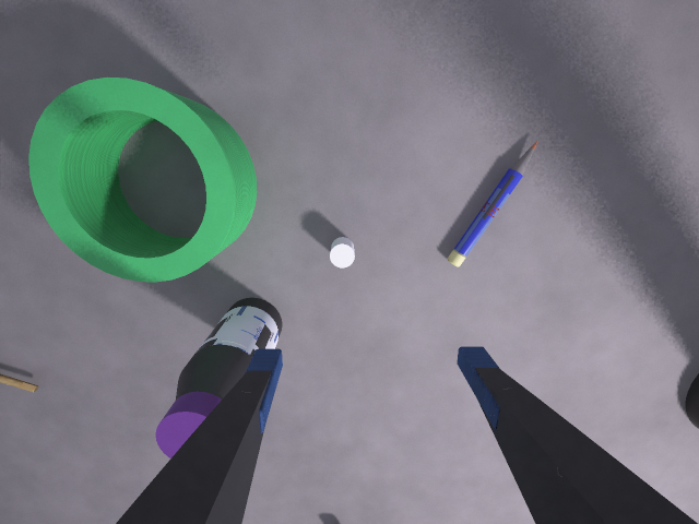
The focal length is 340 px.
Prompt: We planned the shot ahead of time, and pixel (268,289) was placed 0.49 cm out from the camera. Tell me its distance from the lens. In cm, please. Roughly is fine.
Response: I think there's been a mix-up: it looks like 25 cm, not 0.49 cm.

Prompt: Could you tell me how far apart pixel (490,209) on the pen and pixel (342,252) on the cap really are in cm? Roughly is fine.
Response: 10 cm

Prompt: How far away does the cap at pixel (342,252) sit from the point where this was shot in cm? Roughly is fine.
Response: 22 cm

